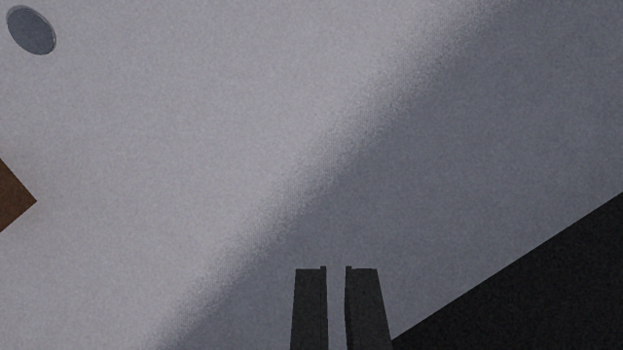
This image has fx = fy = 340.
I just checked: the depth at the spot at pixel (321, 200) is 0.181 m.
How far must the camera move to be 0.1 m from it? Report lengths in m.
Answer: 0.081
